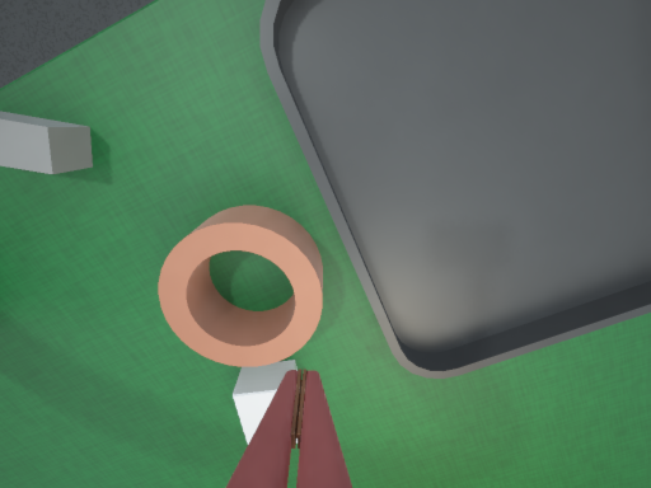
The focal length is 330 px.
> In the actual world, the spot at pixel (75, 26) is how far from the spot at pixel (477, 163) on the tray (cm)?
It's about 126.7 cm.
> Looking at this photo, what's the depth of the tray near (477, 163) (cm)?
Maybe 24.1 cm.
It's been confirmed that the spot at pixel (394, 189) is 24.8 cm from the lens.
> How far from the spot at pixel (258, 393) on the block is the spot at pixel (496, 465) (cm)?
Straight line: 27.8 cm.
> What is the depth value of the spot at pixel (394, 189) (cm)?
That's 24.8 cm.
